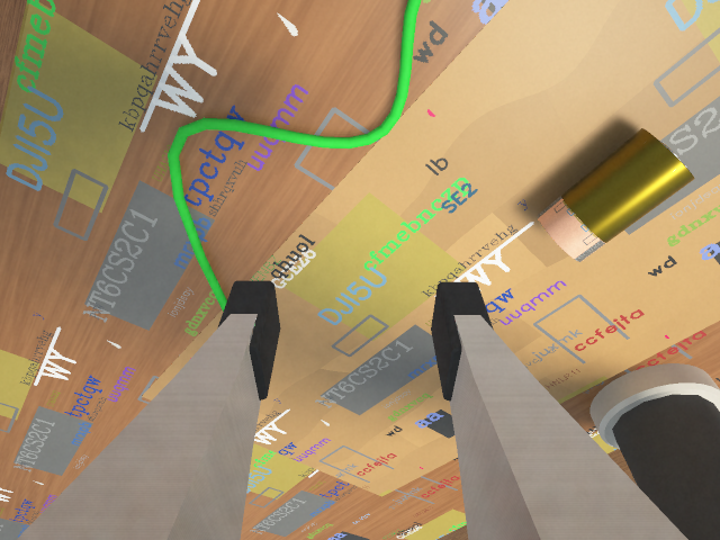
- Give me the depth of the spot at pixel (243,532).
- 51.1 centimeters.
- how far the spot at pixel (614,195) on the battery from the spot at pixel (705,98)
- 6.3 centimeters.
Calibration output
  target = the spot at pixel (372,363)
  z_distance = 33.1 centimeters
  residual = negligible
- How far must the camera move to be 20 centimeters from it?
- 13.1 centimeters.
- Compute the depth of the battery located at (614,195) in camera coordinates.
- 21 centimeters.
